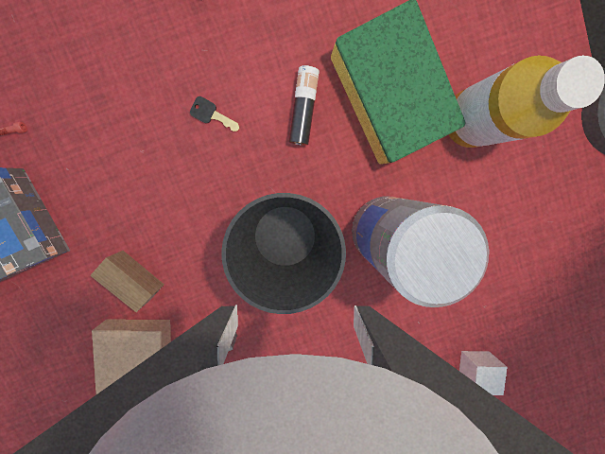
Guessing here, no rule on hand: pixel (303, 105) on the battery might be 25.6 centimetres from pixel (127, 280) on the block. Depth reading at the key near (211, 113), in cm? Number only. 29.7
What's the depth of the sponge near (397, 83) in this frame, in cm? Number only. 26.7
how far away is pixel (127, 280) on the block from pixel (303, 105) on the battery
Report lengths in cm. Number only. 21.9
